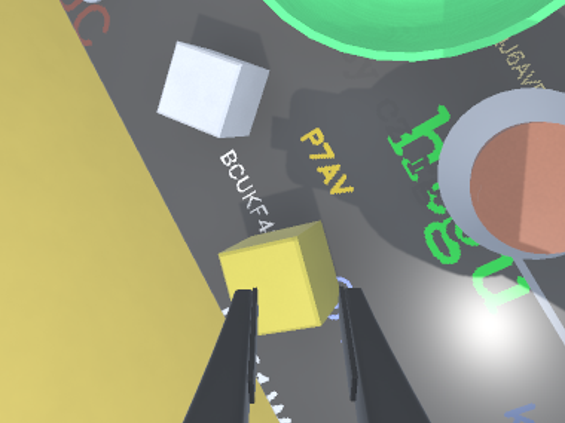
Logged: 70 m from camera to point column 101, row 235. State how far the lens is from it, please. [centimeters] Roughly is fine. About 70 cm, going by the photo. Is 70 m a typo?
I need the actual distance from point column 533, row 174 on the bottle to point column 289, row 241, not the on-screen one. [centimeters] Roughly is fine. approx. 11 cm
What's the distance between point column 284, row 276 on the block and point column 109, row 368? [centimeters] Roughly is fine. approx. 47 cm
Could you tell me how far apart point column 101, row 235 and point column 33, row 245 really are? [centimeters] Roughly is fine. approx. 11 cm
